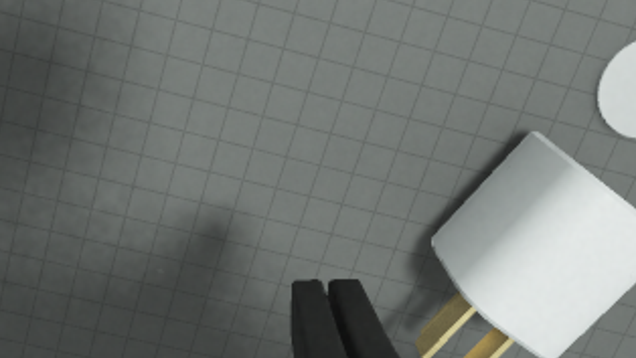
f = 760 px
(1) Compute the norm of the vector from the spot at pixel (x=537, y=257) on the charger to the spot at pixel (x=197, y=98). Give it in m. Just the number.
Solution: 0.082
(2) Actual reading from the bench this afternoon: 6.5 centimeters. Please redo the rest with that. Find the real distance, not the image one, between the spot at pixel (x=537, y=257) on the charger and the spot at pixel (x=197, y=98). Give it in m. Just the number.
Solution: 0.065
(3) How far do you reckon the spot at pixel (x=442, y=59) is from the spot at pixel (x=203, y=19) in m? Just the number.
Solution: 0.045
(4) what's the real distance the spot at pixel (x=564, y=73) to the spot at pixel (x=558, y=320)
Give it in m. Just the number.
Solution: 0.046
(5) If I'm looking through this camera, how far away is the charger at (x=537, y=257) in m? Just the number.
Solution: 0.131
